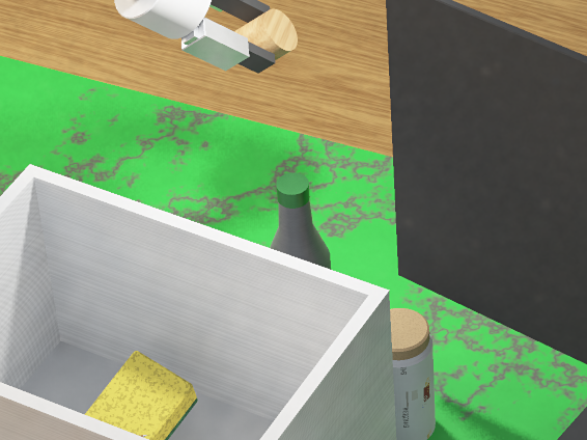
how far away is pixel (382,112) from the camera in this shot about 3.93 metres
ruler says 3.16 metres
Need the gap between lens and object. 3.16 metres
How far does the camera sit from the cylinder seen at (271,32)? about 2.16 metres
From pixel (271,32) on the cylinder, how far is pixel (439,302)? about 0.26 metres
